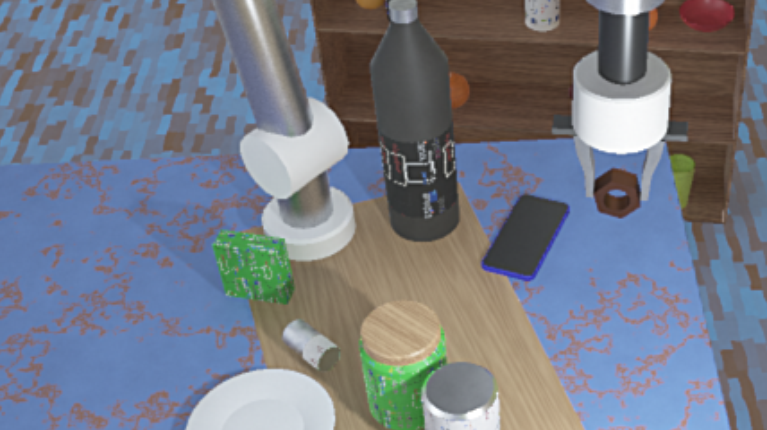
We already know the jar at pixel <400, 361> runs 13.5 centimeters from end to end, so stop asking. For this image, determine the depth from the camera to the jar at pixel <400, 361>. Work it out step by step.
Real size ≈ 13.5 cm (given)
Opposite edges: (395, 301), (416, 428)
Apparent size = √((416 - 395)² + (428 - 301)²) = 129 px
Focal length ≈ 1180 px
Distance = focal length · real size / apparent size = 1180 · 13.5 / 129 = 123.5 cm
